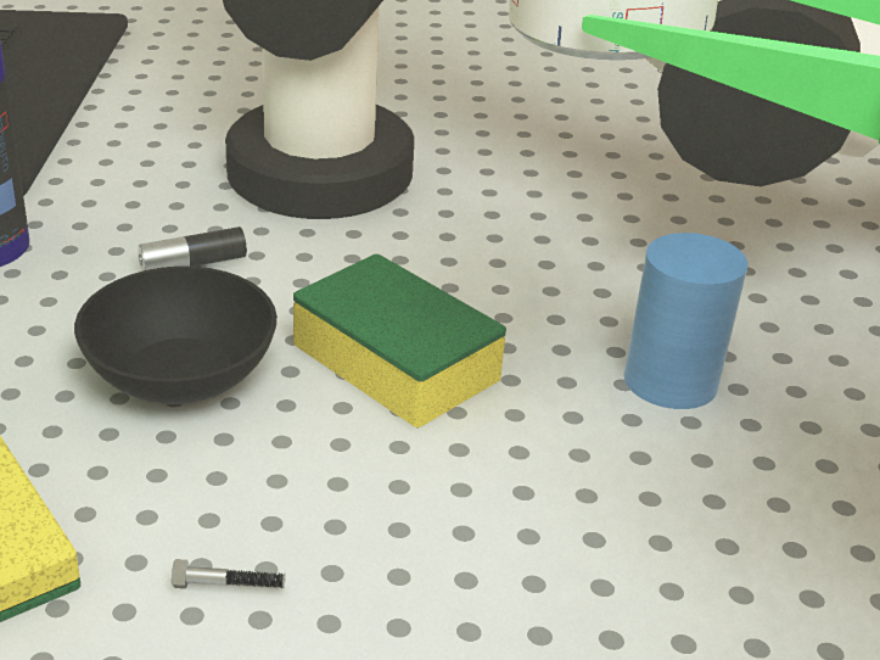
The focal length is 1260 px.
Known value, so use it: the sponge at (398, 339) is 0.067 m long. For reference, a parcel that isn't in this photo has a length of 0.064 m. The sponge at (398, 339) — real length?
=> 0.067 m
